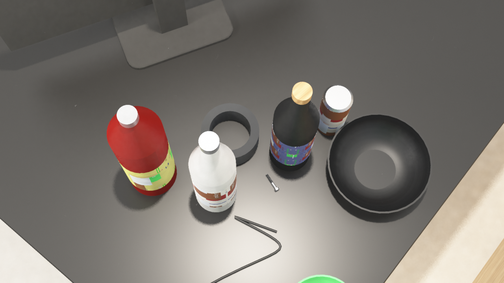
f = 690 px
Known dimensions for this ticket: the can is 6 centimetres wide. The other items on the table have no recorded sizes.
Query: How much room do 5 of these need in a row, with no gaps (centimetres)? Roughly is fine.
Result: 30 centimetres.
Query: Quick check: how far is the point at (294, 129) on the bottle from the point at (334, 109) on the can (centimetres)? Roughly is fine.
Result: 15 centimetres.
